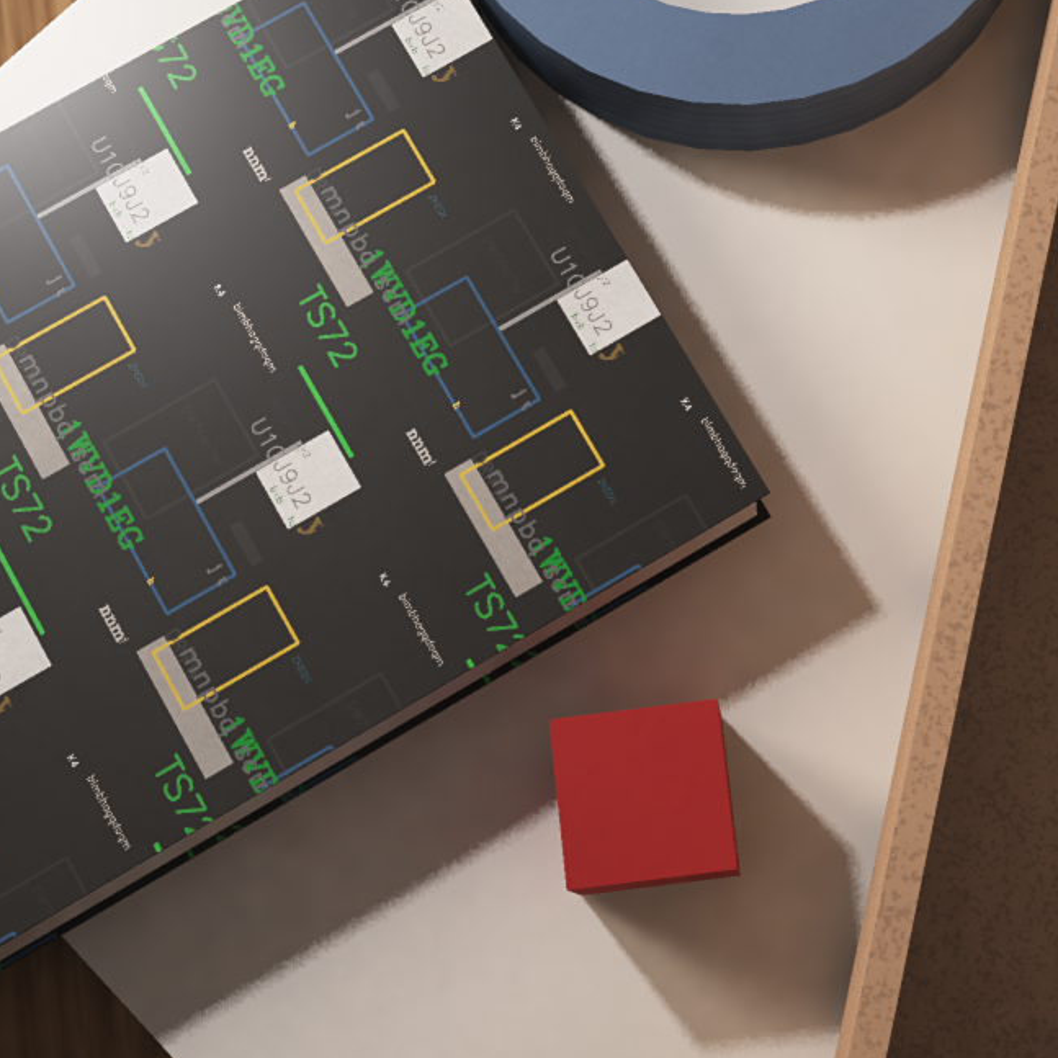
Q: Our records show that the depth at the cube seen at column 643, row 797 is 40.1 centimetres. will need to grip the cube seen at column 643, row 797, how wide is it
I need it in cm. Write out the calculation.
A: Distance from the camera = 40.1 cm (as stated)
Opposite edges: (558, 808), (730, 787)
Span in the image = sqrt((730 - 558)^2 + (808 - 787)^2) = 173 px
Focal length ≈ 2430 px
Real span = distance from the camera * span in the image / focal length = 40.1 * 173 / 2430 = 2.9 cm
